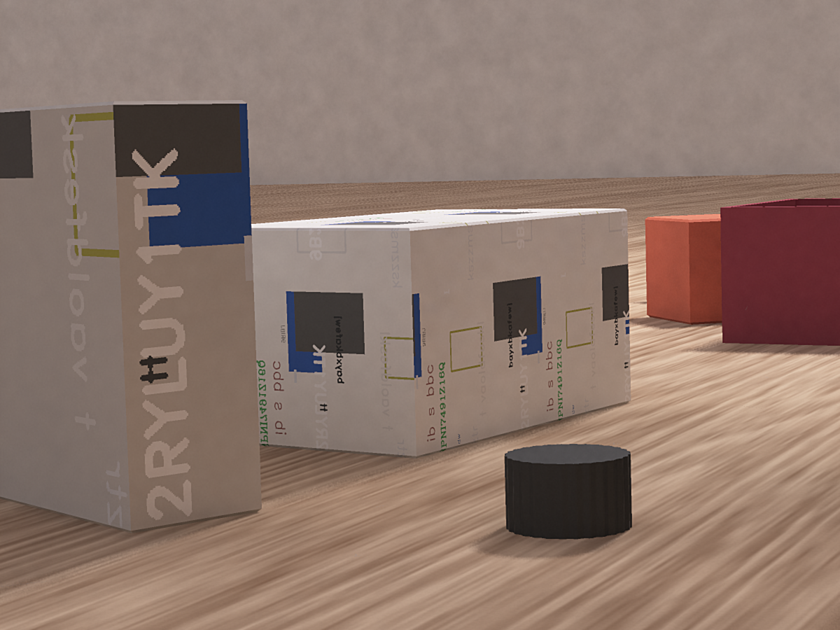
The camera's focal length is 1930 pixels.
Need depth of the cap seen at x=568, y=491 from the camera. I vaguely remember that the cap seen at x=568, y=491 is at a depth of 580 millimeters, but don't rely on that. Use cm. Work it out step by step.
Actual span ≈ 2.7 cm
Opposite edges: (505, 493), (631, 490)
Apparent span = √((631 − 505)² + (493 − 490)²) = 126 px
Depth = focal length × actual span ÷ apparent span = 1930 × 2.7 ÷ 126 = 41.4 cm
